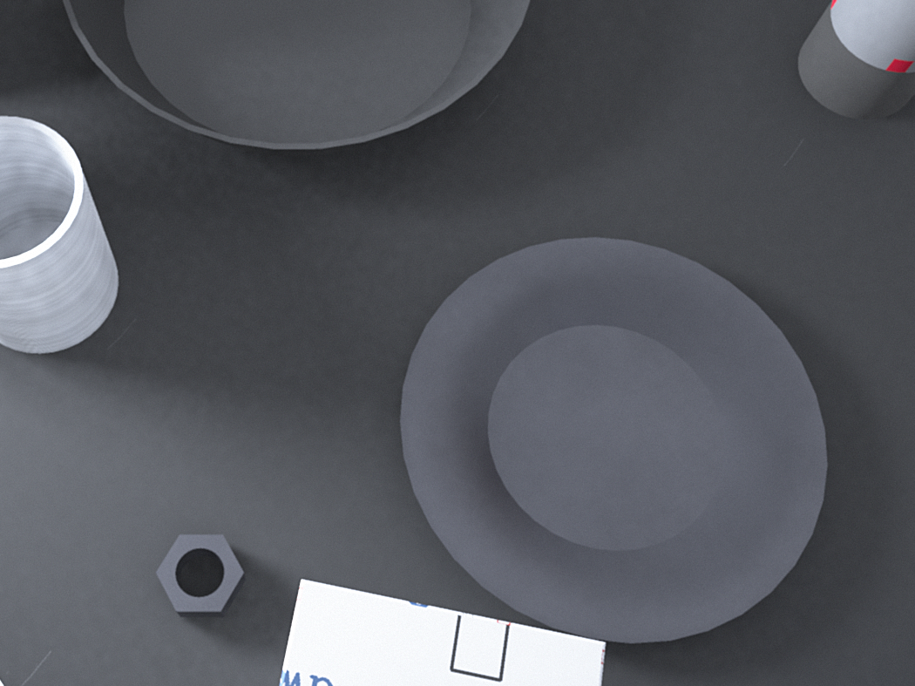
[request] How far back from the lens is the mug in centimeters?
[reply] 52.9 cm
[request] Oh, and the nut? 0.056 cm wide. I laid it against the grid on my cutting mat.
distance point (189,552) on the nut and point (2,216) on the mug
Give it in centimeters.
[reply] 18.5 cm
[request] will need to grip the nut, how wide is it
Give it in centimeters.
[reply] Roughly 3.1 cm. The 0.056 cm figure must have the wrong number or unit.
